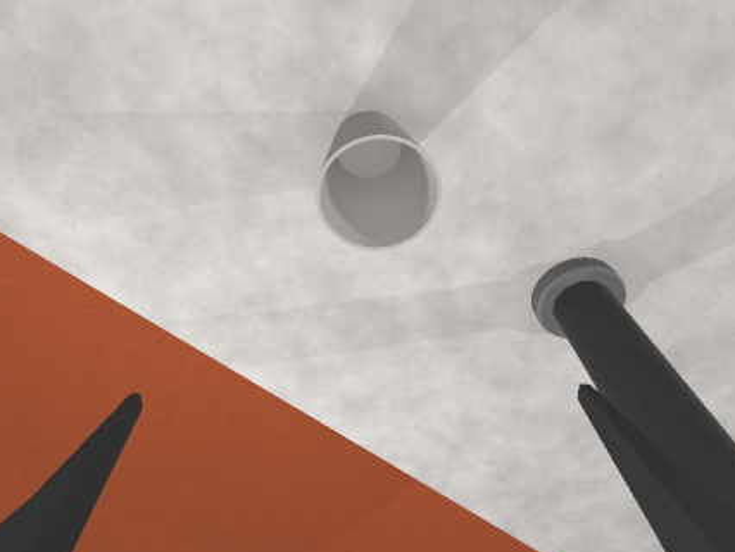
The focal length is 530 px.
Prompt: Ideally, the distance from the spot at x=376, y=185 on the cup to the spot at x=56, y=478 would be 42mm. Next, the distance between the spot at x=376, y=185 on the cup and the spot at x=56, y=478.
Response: 389mm

